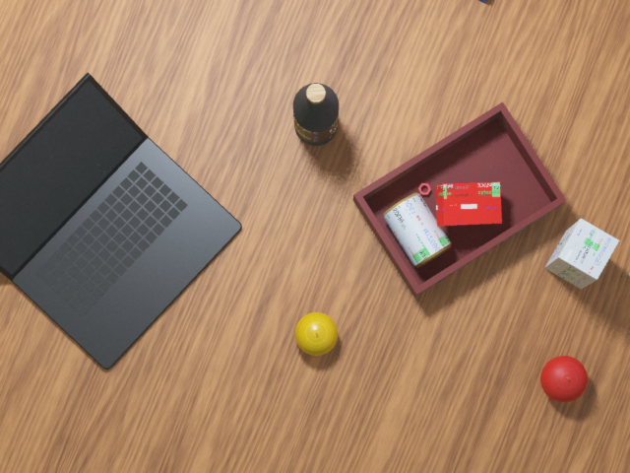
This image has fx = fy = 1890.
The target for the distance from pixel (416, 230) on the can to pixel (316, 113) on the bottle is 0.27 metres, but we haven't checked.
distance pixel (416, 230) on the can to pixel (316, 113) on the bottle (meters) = 0.28
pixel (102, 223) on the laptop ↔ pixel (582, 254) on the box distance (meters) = 0.82
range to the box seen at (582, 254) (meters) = 3.07
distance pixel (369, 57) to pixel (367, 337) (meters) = 0.49
